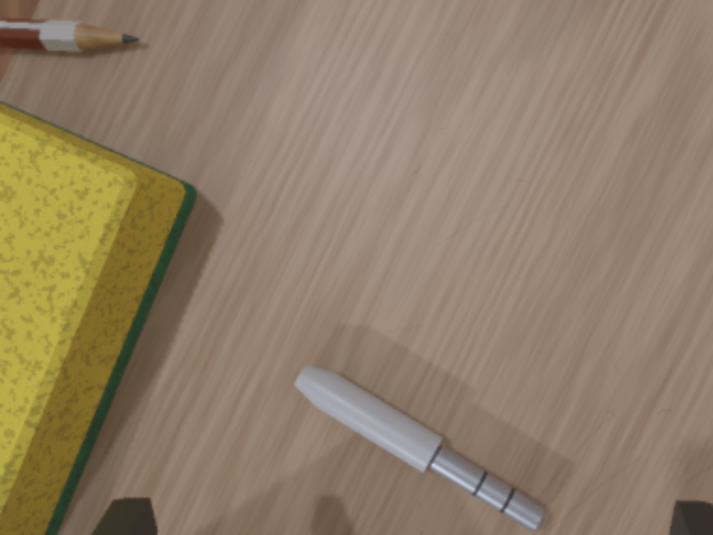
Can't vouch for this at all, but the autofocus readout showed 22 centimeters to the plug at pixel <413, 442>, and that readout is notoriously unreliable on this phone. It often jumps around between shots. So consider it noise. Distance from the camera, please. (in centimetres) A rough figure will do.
19 centimeters
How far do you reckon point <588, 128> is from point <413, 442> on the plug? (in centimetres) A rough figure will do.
9 centimeters
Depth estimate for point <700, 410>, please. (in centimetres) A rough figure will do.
18 centimeters
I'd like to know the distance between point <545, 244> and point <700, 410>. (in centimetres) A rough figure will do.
5 centimeters
